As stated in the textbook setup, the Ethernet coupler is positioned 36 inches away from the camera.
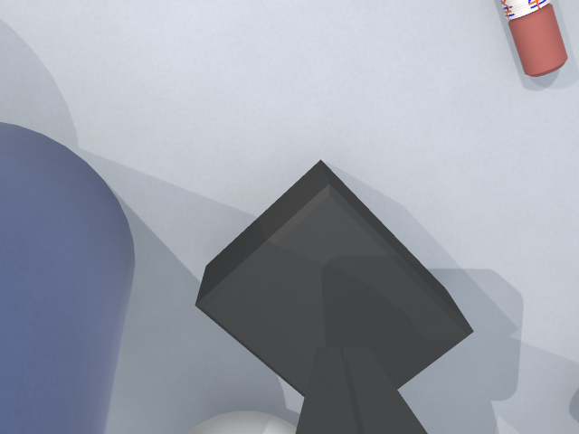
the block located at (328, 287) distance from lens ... 4 inches.
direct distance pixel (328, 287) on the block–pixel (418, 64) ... 2 inches.
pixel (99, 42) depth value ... 4 inches.
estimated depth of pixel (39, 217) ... 3 inches.
